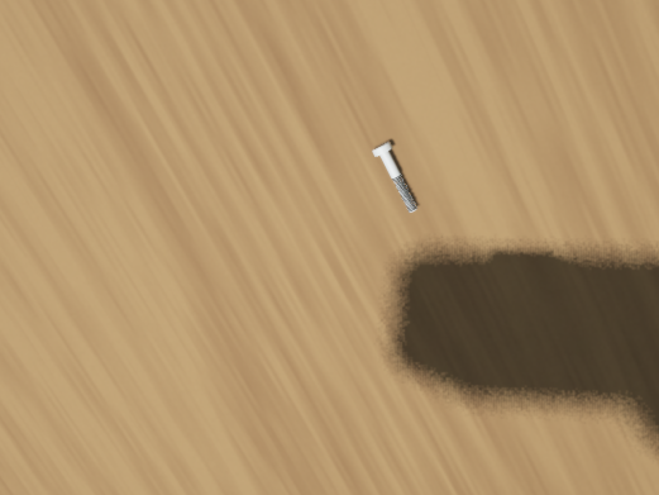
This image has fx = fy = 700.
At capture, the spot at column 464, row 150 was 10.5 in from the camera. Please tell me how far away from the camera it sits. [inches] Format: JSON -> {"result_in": 10.5}
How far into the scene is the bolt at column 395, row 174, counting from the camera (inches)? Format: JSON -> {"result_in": 10.5}
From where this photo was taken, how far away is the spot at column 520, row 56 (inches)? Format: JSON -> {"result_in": 10}
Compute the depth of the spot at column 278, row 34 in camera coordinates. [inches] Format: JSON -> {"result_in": 10.4}
